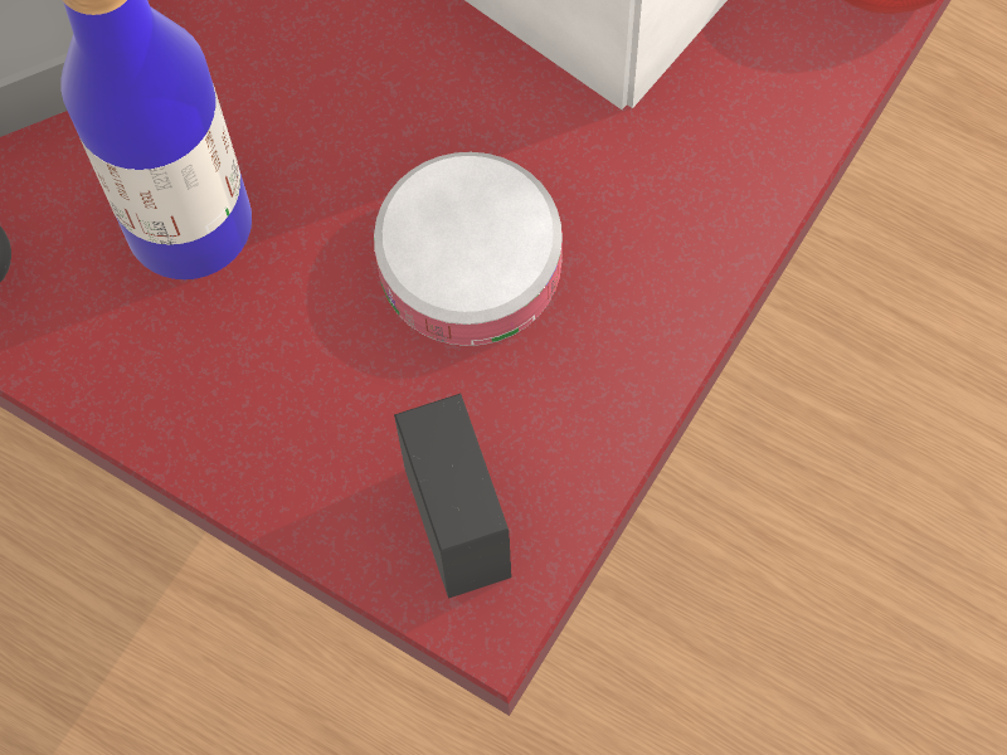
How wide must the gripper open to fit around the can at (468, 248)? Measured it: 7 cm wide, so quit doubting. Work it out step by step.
Physical span: about 7.0 cm (given)
No estimate is needed, so the answer is 7.0 cm.
